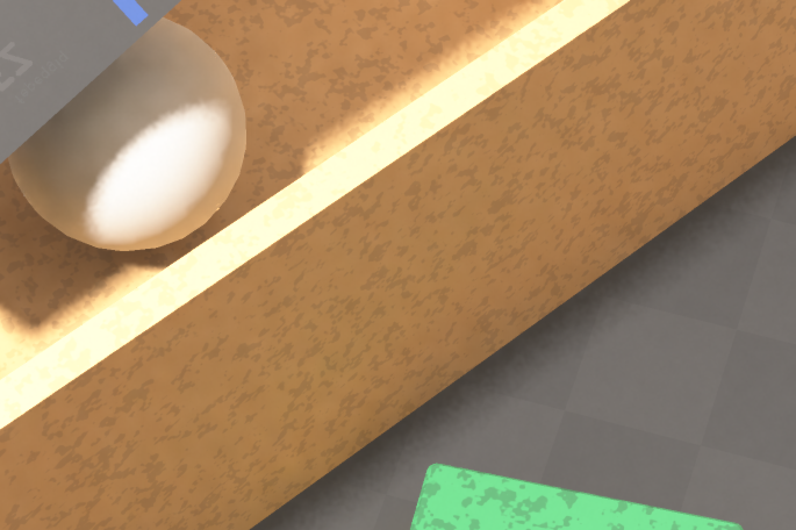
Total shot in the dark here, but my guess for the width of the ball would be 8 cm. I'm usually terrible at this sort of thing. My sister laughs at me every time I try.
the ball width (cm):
6
